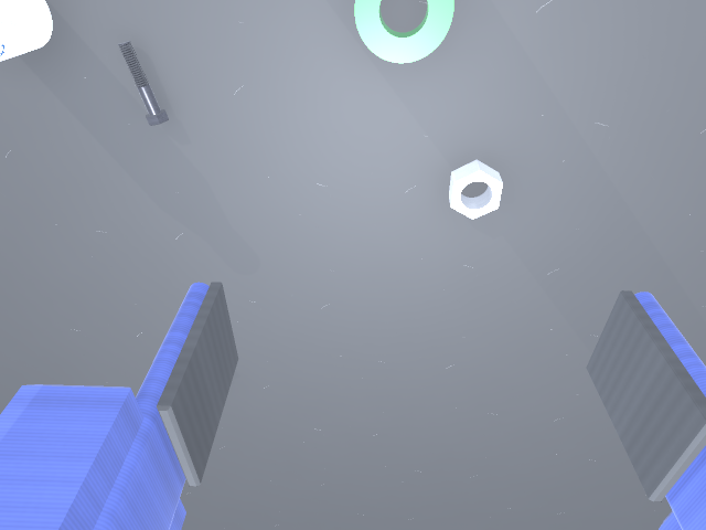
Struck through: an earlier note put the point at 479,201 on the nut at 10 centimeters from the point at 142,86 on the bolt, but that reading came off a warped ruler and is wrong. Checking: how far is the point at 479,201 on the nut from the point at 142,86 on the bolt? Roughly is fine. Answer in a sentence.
In the real scene, the point at 479,201 on the nut and the point at 142,86 on the bolt are separated by 28 centimeters, point to point.
